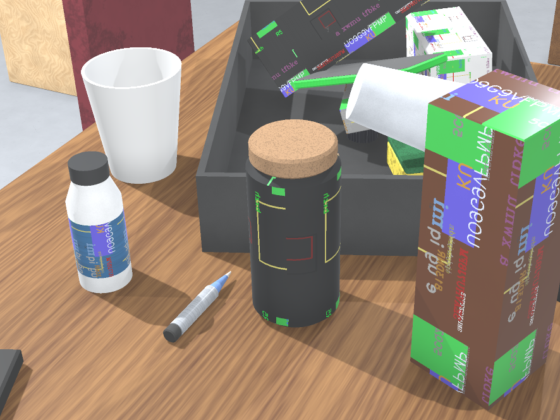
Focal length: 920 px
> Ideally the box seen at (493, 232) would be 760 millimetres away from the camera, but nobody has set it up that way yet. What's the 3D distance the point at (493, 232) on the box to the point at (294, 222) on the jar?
146 millimetres
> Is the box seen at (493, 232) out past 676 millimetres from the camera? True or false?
False
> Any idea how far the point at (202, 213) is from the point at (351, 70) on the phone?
234 millimetres
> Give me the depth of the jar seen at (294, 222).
636 millimetres
